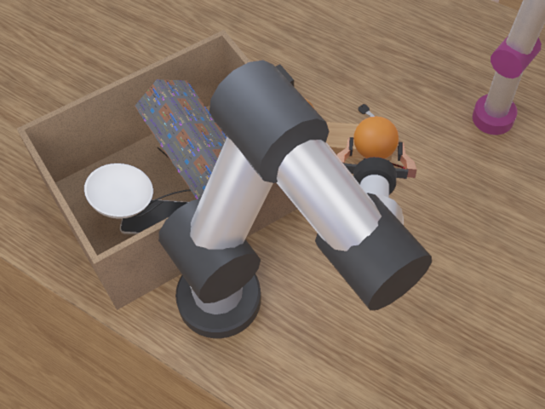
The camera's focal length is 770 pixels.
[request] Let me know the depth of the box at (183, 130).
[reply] 48.2 inches.
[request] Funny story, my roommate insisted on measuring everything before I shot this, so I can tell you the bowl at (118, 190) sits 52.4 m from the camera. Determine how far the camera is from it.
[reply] I think there's been a mix-up: it looks like 52.4 inches, not 52.4 m.
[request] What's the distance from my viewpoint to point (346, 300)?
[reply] 50.6 inches.
